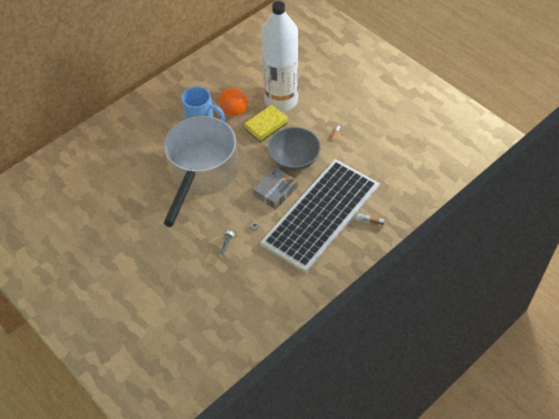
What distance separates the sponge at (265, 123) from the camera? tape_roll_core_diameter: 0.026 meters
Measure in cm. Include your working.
Real size ≈ 9.9 cm
Edge pixels: (250, 134), (281, 112)
Size in pixels = √((281 - 250)² + (134 - 112)²) = 38 px
Focal length ≈ 810 px
Depth = focal length · real size / size in pixels = 810 · 9.9 / 38 = 211.0 cm
